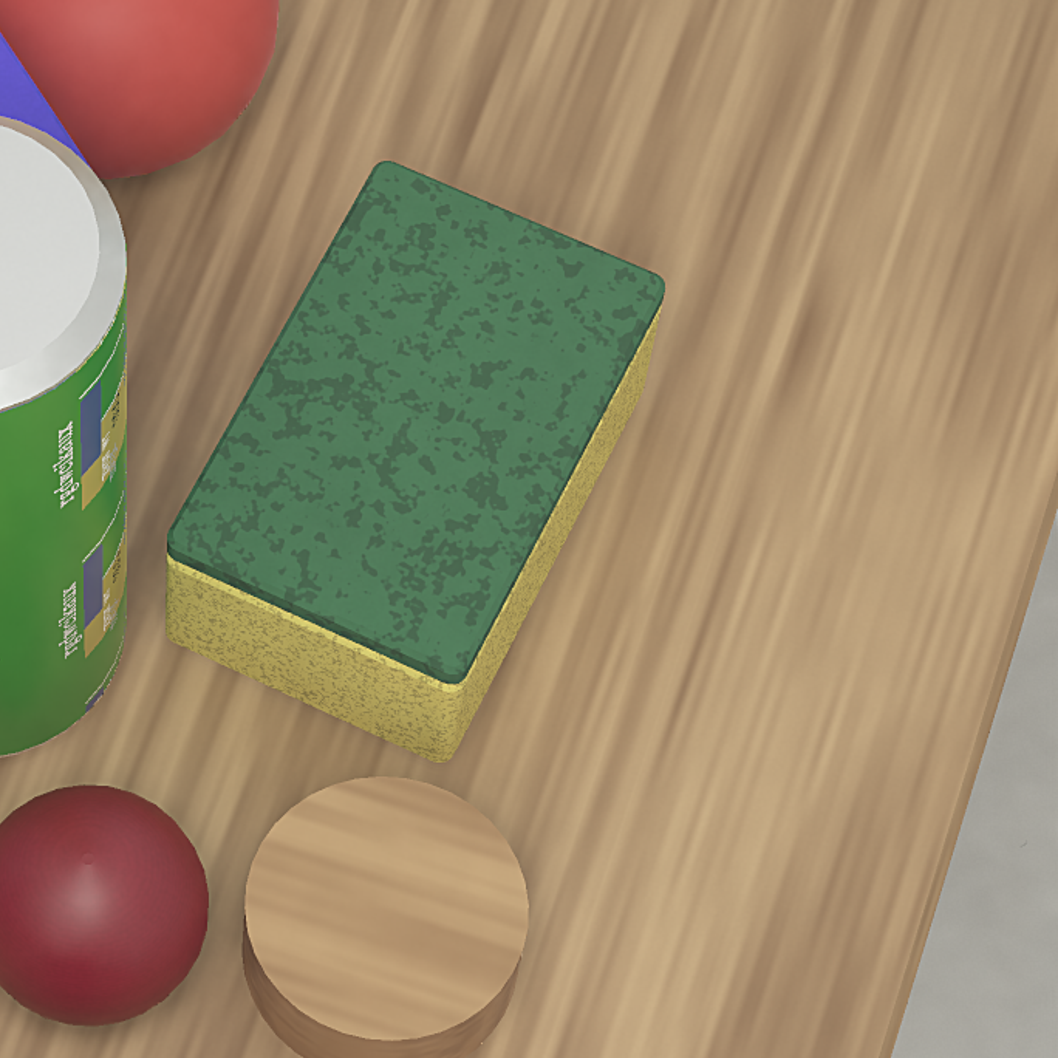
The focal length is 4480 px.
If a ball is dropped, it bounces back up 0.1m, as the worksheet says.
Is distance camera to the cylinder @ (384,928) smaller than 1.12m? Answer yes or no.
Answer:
yes
